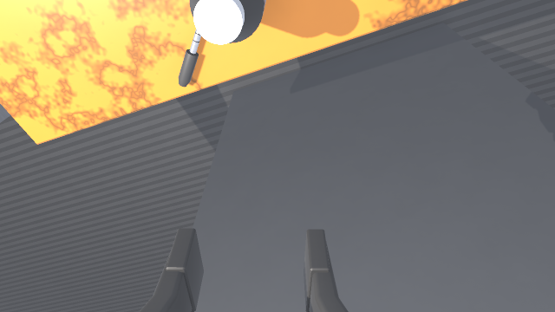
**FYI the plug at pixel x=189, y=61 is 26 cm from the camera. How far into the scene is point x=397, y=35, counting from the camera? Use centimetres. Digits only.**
87.4

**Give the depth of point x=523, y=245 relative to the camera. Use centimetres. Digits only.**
35.8

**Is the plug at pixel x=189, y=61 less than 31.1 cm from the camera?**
Yes

